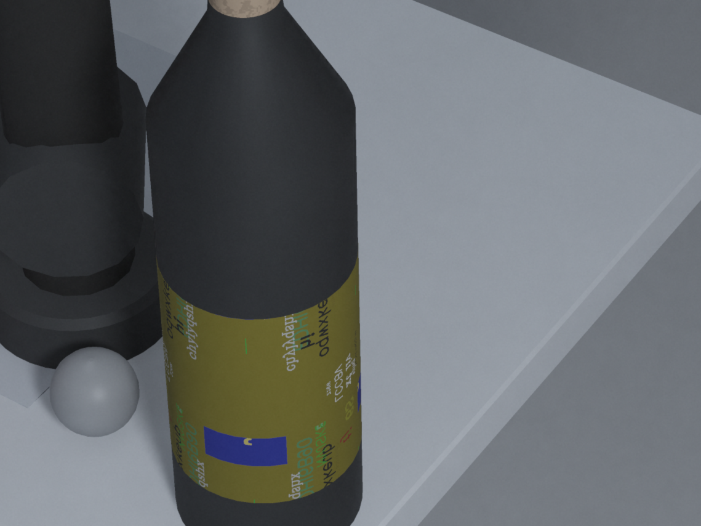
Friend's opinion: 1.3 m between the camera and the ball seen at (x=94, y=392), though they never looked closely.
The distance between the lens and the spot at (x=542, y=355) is 1.5 m.
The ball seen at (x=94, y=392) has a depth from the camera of 1.5 m.
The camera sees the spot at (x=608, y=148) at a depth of 1.6 m.
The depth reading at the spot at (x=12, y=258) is 1.5 m.
